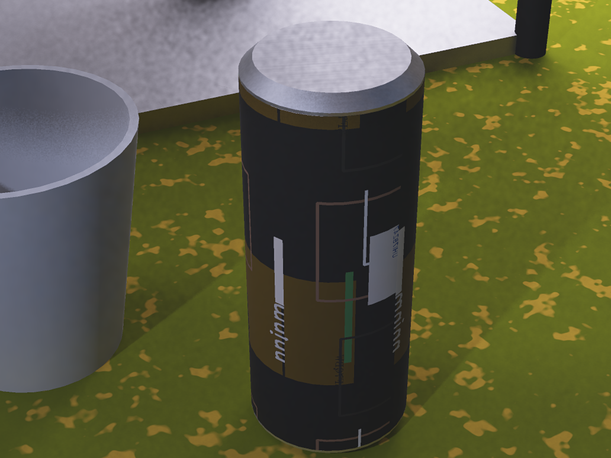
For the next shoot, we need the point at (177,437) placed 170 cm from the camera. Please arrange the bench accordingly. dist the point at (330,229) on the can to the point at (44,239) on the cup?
About 9.5 cm

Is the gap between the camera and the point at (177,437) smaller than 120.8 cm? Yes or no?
Yes

